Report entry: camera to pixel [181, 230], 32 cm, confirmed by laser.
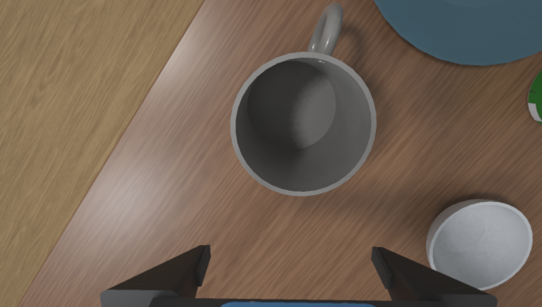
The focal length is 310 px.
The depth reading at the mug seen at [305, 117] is 28.4 cm.
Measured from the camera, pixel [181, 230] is 32 cm away.
